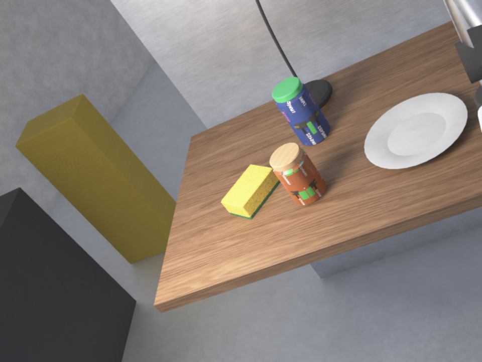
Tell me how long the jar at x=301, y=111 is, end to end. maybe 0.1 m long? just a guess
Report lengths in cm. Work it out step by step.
Depth ≈ 143.1 cm
Edge pixels: (281, 81), (321, 141)
Apparent size = √((321 − 281)² + (141 − 81)²) = 72 px
Focal length ≈ 690 px
True size = depth × apparent size ÷ focal length = 143.1 × 72 ÷ 690 = 14.9 cm
